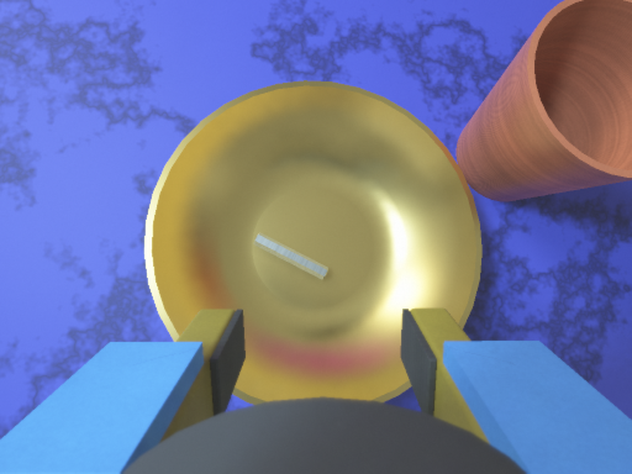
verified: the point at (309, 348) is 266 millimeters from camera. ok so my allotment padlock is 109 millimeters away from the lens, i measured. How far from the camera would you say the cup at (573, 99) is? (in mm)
282 millimeters

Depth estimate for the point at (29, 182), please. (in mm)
277 millimeters

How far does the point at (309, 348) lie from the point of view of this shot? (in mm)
266 millimeters

